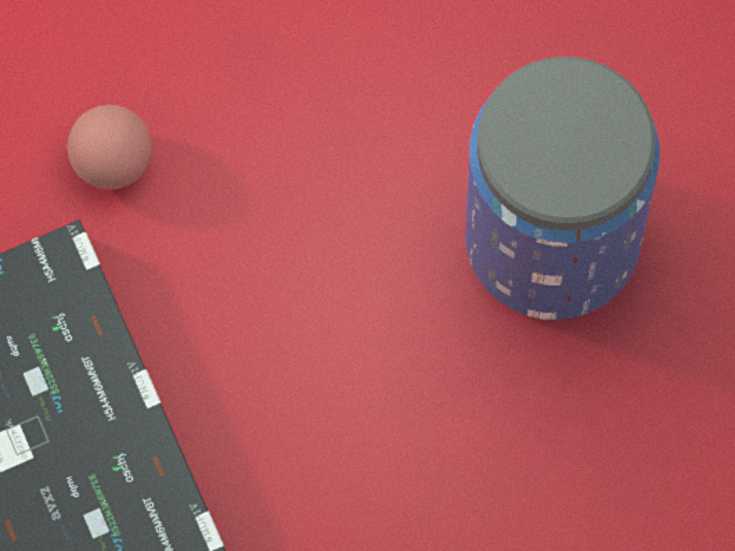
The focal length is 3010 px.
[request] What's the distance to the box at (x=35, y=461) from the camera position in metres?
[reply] about 1.47 meters
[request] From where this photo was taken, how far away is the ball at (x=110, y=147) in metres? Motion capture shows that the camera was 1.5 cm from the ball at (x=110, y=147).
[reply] About 1.5 meters, going by the photo. Is 1.5 cm a typo?
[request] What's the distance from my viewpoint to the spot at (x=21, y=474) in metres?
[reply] about 1.47 meters
